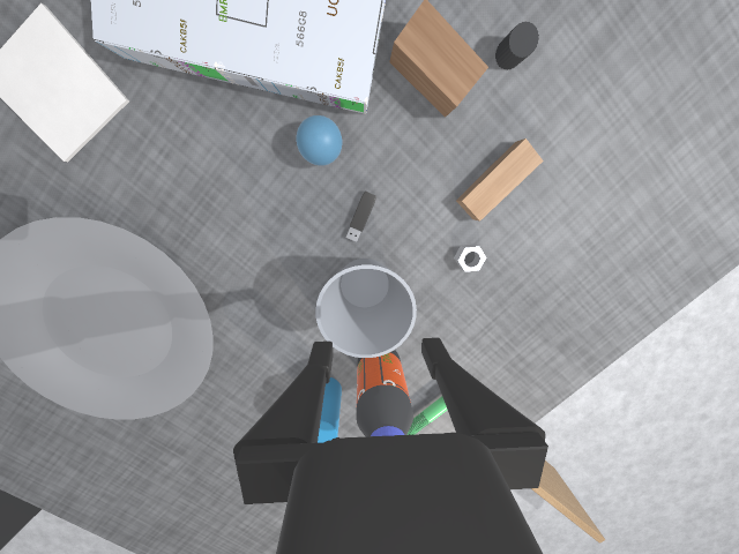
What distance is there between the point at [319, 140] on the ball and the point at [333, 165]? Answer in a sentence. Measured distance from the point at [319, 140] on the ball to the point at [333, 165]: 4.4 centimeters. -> The stated value is 4.4 centimeters.
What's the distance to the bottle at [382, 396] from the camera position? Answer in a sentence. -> The depth is 24.8 centimeters.
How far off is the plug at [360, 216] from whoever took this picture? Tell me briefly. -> Depth: 28.2 centimeters.
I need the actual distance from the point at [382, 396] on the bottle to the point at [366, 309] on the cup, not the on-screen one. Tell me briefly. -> 9.4 centimeters
